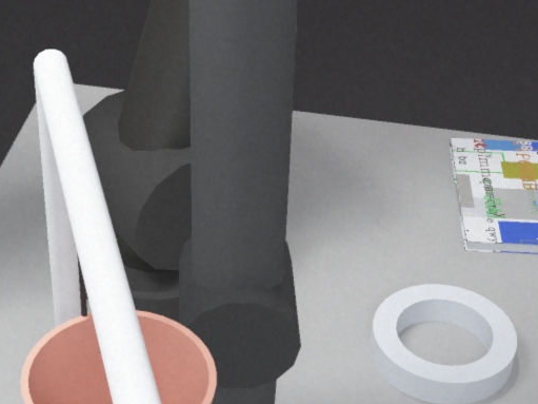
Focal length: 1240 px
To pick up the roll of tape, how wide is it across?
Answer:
About 4.3 in
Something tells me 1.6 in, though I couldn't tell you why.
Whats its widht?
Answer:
About 4.3 in
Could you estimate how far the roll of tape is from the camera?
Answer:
About 37.1 in
